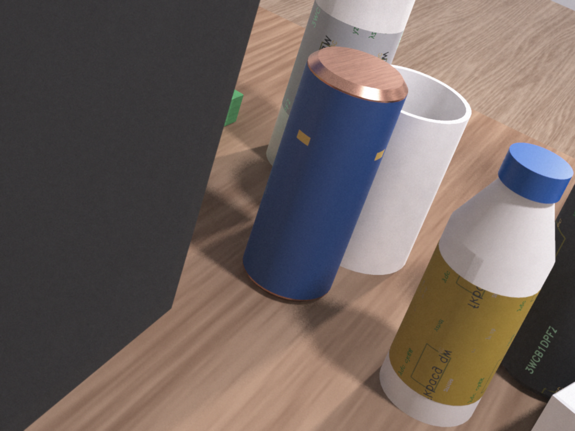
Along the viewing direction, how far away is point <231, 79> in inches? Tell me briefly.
Maybe 11.6 in.

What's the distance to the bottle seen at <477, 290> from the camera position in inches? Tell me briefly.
That's 16.8 in.

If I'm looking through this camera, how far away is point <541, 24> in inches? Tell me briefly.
Close to 172.2 in.

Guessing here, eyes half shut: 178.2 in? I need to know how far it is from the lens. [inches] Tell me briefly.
The depth is 172.2 in.

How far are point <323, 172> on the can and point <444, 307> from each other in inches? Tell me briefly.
Just about 3.6 in.

